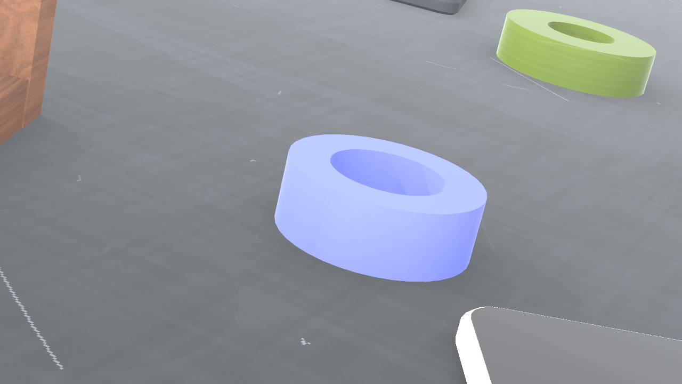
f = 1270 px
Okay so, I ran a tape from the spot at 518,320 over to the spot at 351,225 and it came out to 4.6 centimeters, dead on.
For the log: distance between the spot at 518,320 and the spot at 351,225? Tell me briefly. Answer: You said it's 4.6 centimeters.
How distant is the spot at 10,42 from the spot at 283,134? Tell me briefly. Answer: I get 8.8 centimeters.
